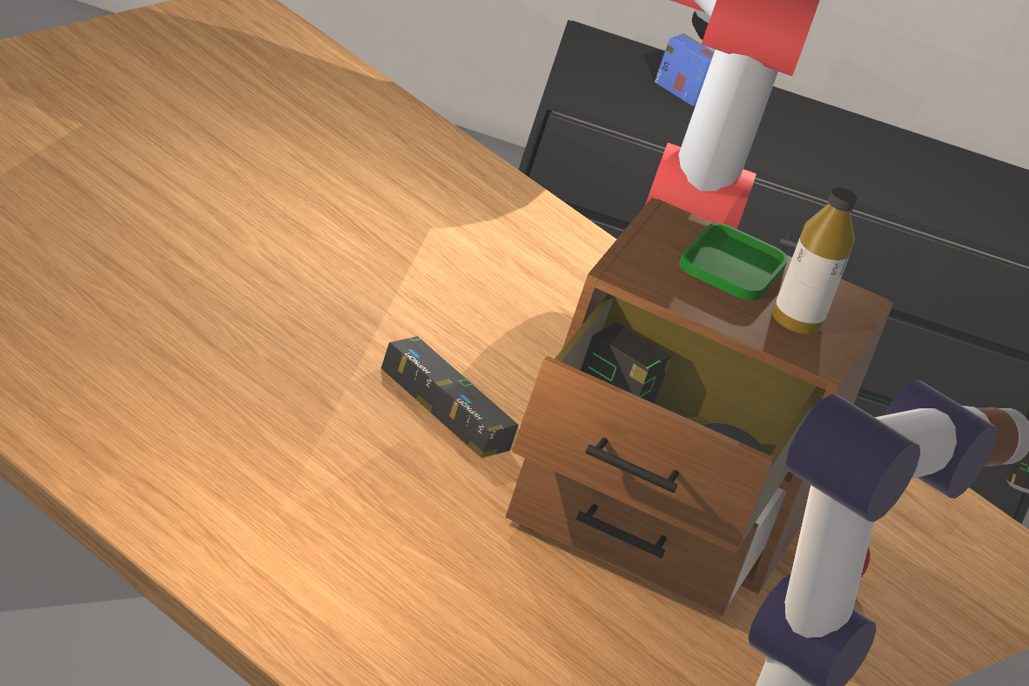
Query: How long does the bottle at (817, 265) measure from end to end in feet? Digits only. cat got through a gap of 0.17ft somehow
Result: 0.6
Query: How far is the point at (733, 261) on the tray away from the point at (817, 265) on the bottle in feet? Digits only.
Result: 0.5
